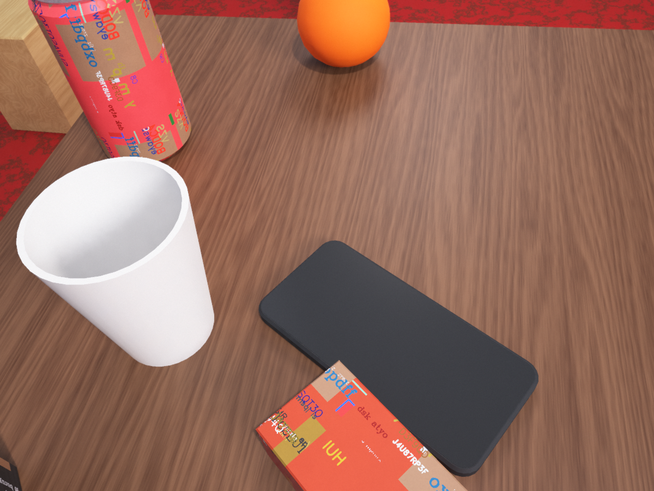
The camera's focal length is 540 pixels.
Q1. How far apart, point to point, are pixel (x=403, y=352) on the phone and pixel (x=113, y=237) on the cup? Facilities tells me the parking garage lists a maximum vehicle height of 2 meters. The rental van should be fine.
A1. 0.165 meters

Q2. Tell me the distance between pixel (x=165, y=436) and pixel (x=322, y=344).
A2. 0.091 meters

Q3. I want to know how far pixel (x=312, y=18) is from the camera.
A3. 0.417 meters

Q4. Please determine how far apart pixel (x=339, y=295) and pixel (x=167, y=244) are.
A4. 0.113 meters

